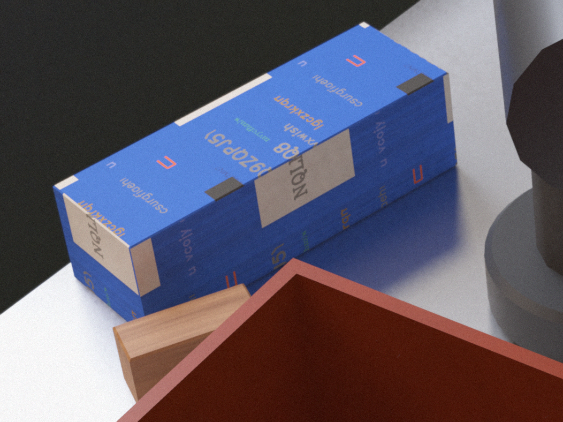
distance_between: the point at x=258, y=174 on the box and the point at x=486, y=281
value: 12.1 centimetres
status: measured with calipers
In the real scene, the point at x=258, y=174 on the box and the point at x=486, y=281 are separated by 12.1 centimetres, point to point.
